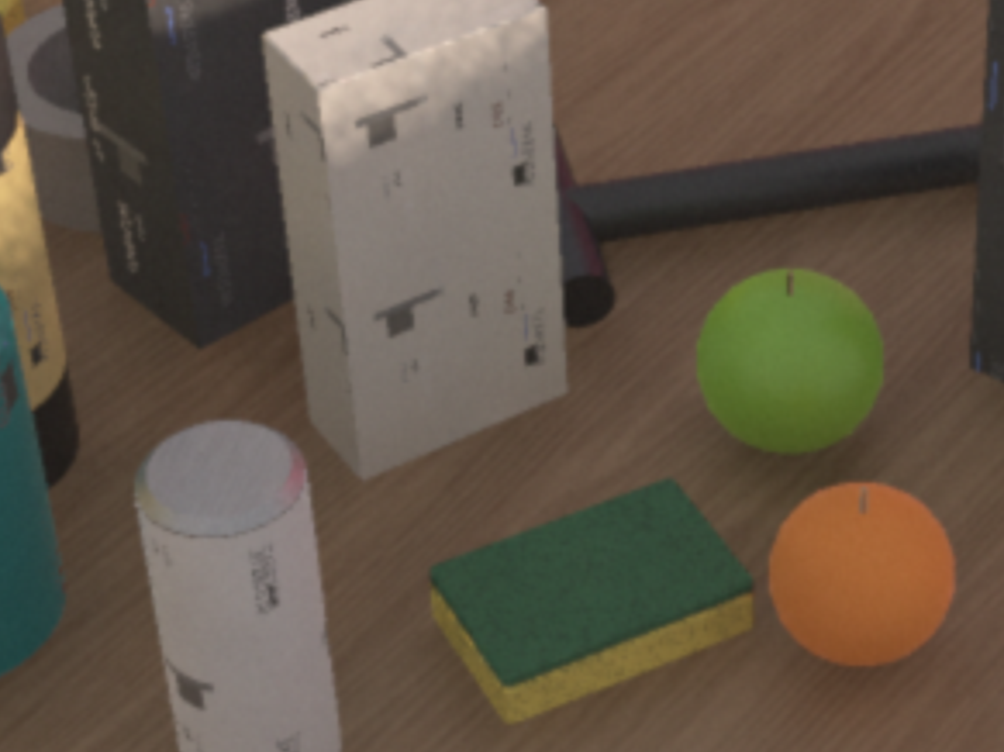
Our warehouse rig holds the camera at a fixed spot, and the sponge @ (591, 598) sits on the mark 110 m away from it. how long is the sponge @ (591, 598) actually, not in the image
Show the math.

110 m can't be right, so I'll go by the picture.
Depth ≈ 108.6 cm
Edge pixels: (456, 651), (721, 545)
Apparent size = √((721 − 456)² + (651 − 545)²) = 285 px
Focal length ≈ 3100 px
Actual size = depth × apparent size / focal length = 108.6 × 285 / 3100 = 10.0 cm
